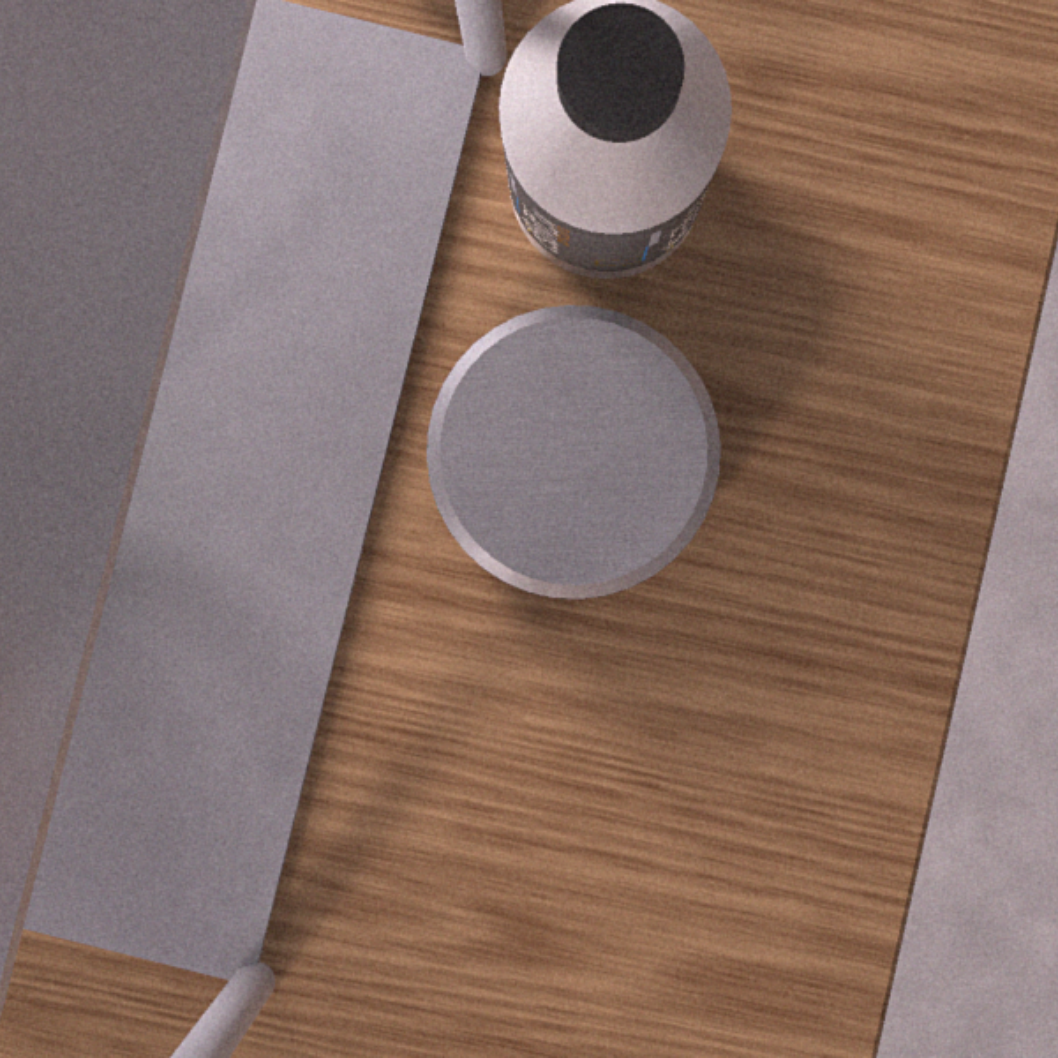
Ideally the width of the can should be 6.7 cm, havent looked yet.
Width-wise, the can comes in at 8.4 cm.
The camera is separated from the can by 54.5 cm.
